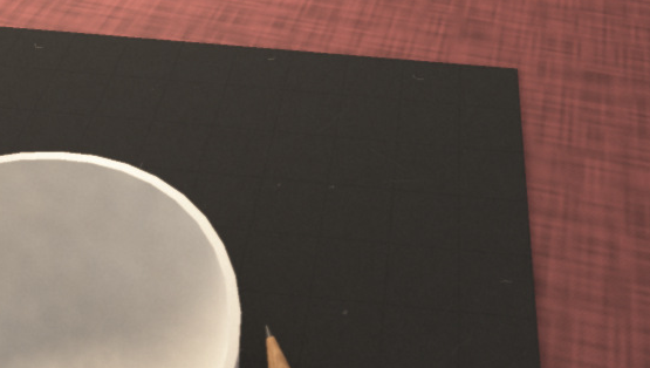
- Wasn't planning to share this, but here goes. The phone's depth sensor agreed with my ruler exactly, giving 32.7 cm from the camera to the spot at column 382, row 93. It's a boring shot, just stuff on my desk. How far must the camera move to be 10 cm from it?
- 22.7 cm
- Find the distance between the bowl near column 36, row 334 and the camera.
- About 23.9 cm
